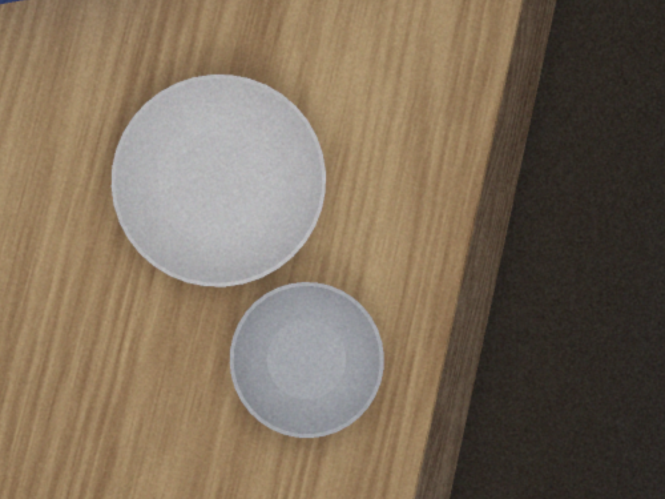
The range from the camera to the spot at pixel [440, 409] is 185.4 cm.
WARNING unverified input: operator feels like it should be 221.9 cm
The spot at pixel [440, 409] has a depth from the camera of 185.4 cm.
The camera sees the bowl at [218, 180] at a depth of 96.8 cm.
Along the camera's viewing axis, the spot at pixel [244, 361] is 94 cm out.
